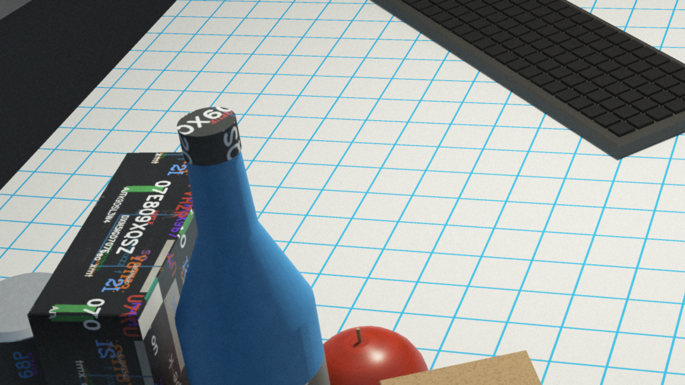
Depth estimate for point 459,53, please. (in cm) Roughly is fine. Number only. 147
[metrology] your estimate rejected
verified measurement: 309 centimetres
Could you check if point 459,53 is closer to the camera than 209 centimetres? no
